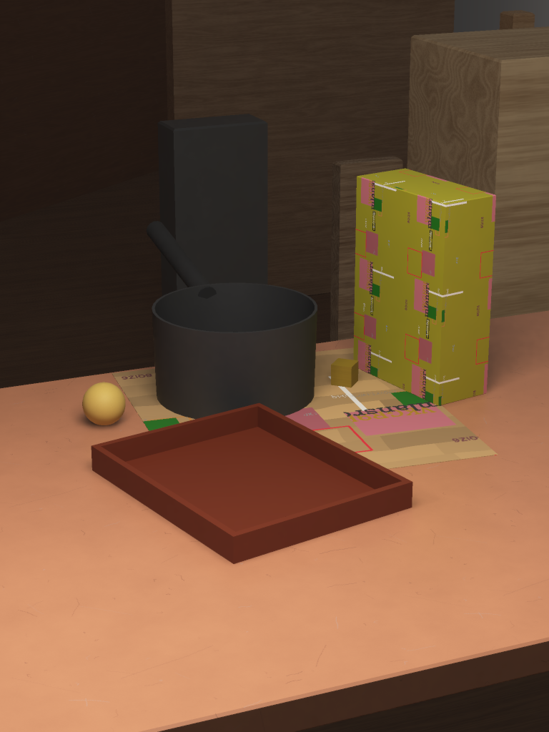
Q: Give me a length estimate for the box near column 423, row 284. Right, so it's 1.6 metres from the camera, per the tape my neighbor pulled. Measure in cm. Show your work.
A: Distance from the camera = 160.0 cm (as stated)
Edges: (416, 395), (427, 174)
Size in the image = √((427 − 416)² + (395 − 174)²) = 221 px
Focal length ≈ 1610 px
Real size = distance from the camera × size in the image / focal length = 160.0 × 221 / 1610 = 22.0 cm
